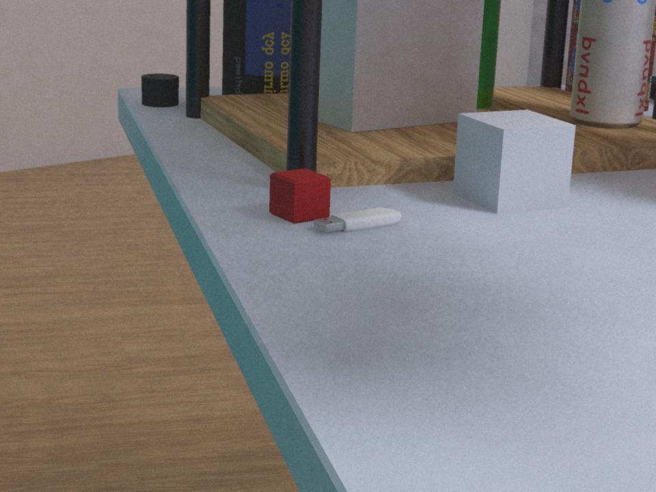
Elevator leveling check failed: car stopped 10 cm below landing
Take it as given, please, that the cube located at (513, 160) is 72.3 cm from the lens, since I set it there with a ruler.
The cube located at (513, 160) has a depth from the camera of 72.3 cm.
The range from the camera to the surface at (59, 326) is 231.5 cm.
